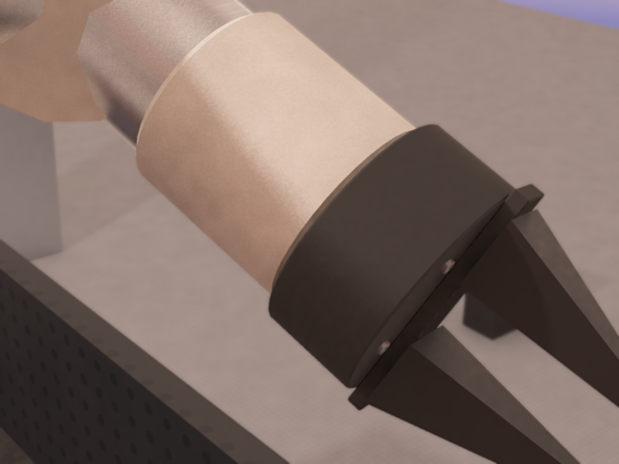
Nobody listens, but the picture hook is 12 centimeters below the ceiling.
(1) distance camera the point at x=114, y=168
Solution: 293 centimeters
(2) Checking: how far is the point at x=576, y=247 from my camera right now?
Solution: 253 centimeters
